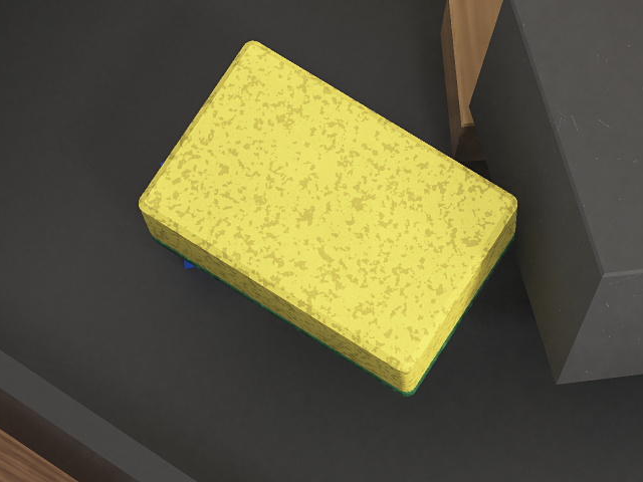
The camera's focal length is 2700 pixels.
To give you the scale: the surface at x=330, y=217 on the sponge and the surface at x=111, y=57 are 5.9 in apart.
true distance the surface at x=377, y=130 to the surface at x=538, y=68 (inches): 1.9
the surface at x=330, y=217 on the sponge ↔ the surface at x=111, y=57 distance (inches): 5.9
